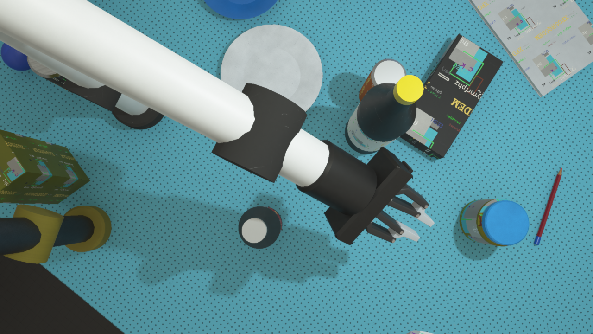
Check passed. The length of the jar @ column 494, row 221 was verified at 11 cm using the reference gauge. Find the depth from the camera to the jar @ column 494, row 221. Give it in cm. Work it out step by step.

True span = 11.0 cm (from the question)
Edges: (459, 222), (528, 222)
Apparent span = 528 - 459 = 69 px
Focal length ≈ 460 px
Depth = focal length * true span / apparent span = 460 * 11.0 / 69 = 73.3 cm
